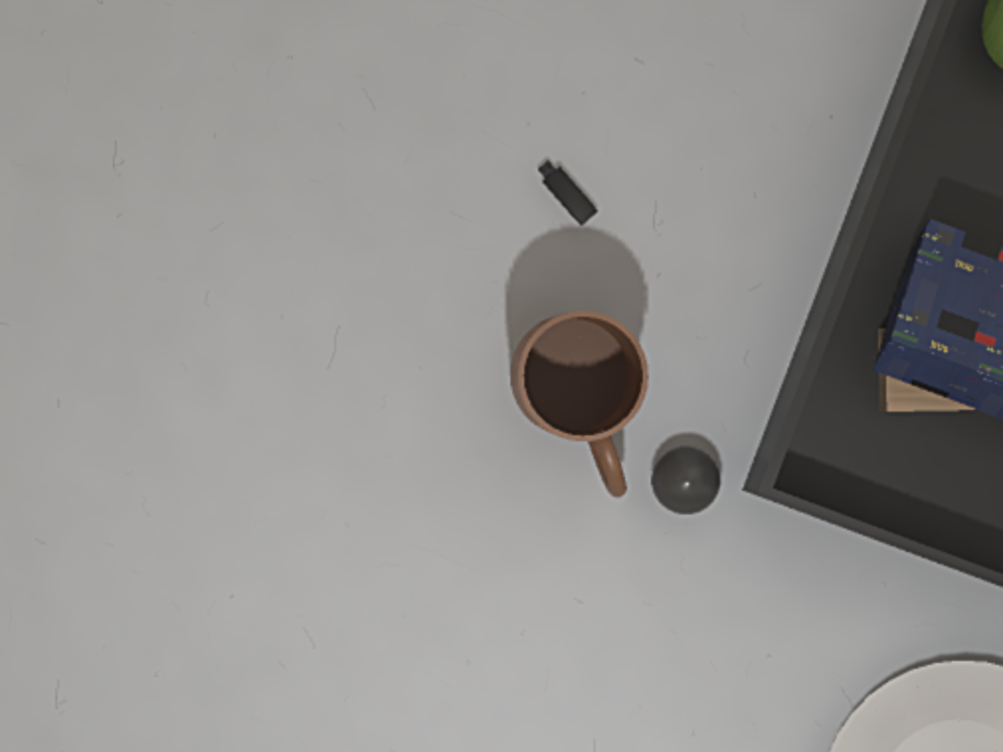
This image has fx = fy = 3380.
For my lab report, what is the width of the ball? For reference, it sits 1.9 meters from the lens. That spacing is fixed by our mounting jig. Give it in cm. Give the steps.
Depth ≈ 190.0 cm (as stated)
Endpoints: (651, 479), (719, 479)
Size in pixels = 719 - 651 = 68 px
True size = depth × size in pixels / focal length = 190.0 × 68 / 3380 = 3.8 cm
